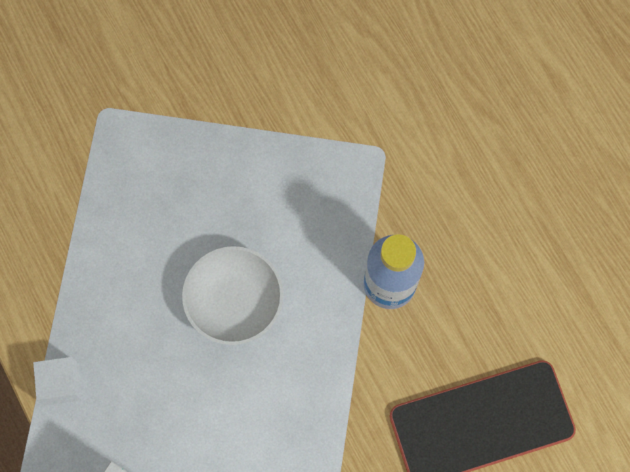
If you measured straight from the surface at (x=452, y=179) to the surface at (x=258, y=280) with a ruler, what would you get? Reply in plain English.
Estimated: 21.5 centimeters.
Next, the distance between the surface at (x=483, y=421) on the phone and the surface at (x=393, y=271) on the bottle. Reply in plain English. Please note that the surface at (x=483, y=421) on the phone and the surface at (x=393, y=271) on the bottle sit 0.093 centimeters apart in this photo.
That 0.093 centimeters doesn't fit this picture. I'd estimate 17.3 centimeters.
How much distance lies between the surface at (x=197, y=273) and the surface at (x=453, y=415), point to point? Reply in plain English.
It's about 27.2 centimeters.
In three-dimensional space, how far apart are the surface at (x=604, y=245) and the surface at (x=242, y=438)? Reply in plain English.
They're about 39.2 centimeters apart.
